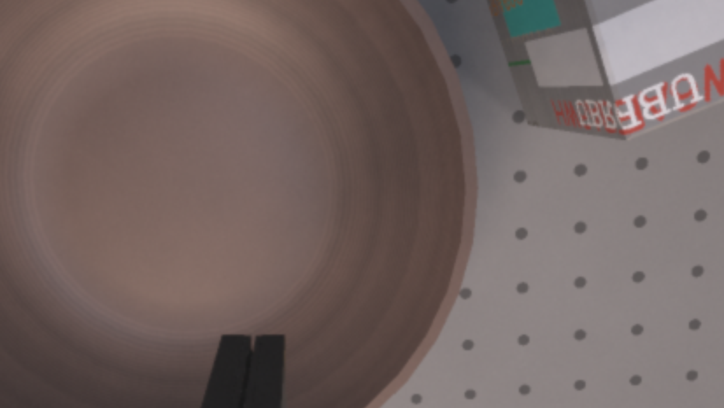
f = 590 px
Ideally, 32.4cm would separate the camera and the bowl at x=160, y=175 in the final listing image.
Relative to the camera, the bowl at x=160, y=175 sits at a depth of 16.4cm.
